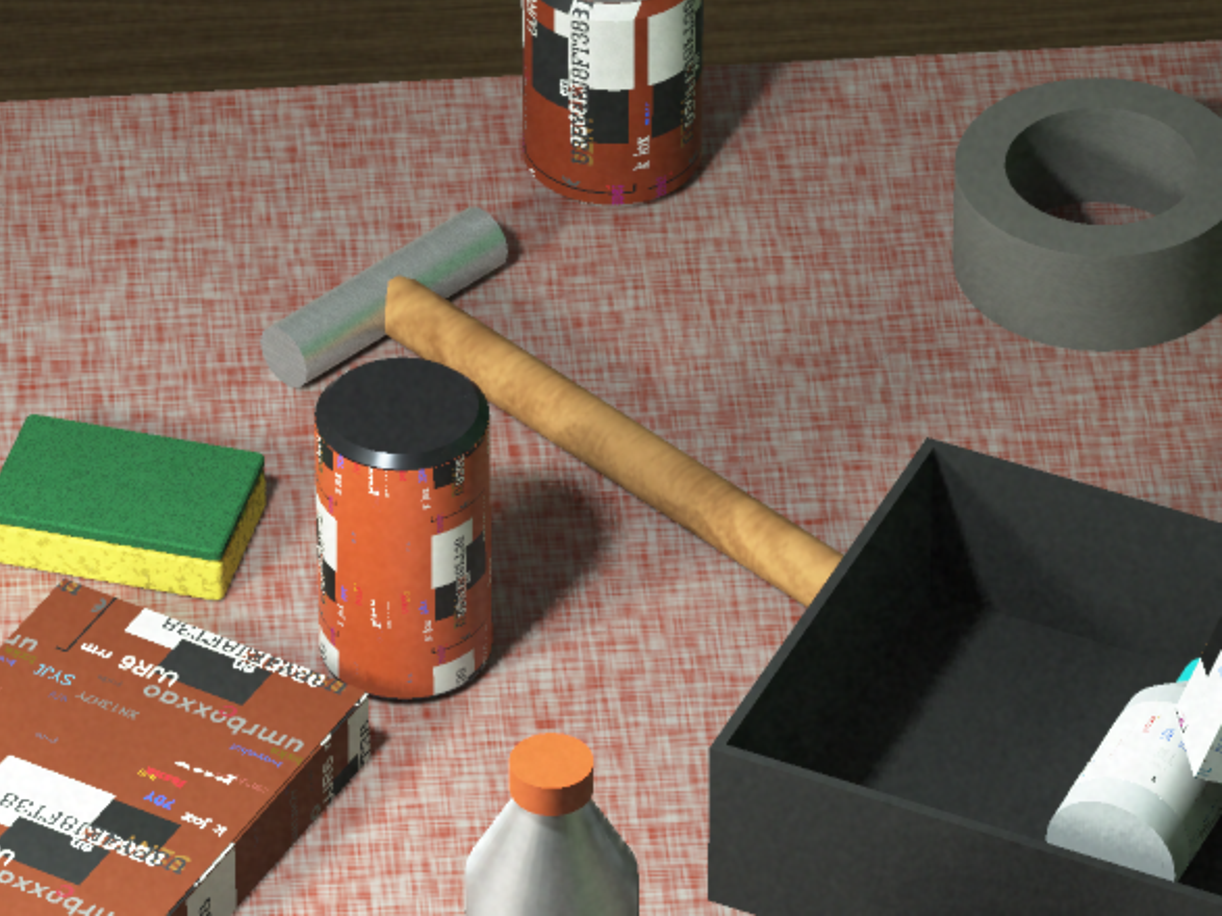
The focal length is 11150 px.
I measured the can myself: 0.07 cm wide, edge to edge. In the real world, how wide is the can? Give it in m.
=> 0.07 cm can't be right. It looks like about 0.07 meters.
